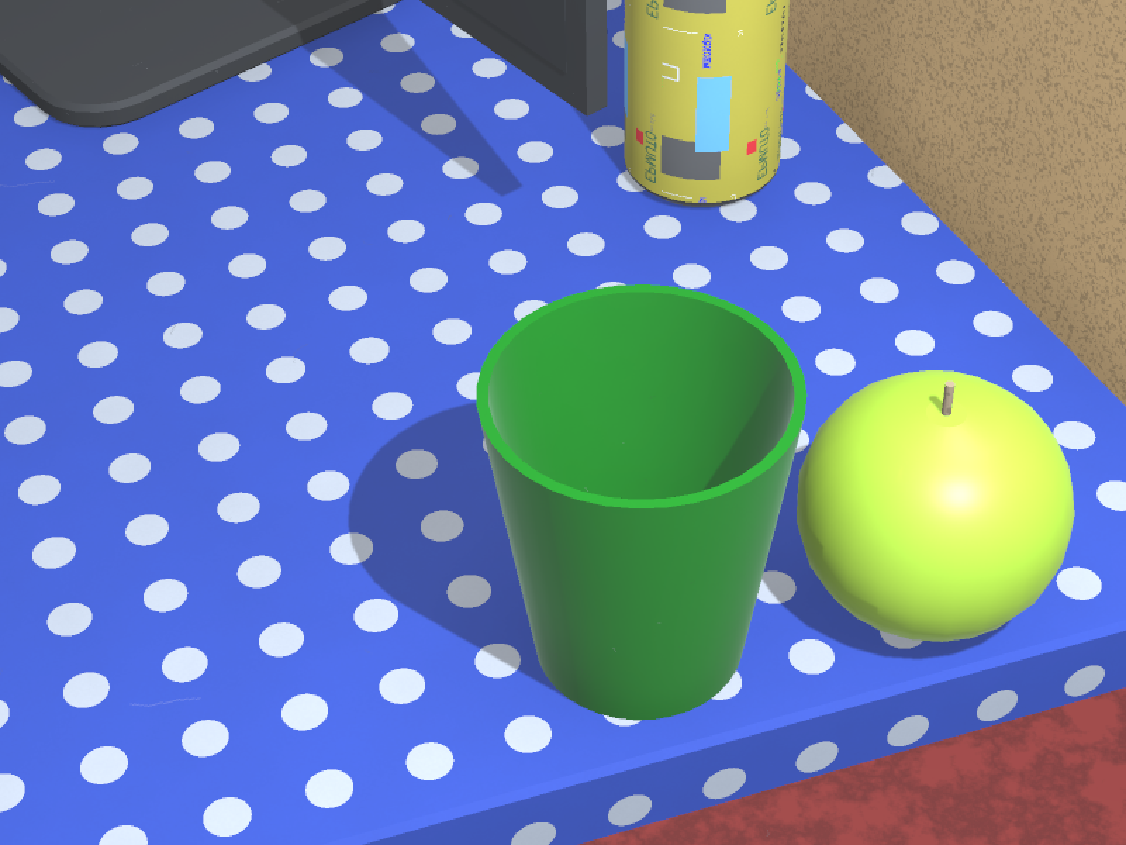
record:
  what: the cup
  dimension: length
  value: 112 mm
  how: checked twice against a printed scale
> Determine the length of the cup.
112 mm end to end.
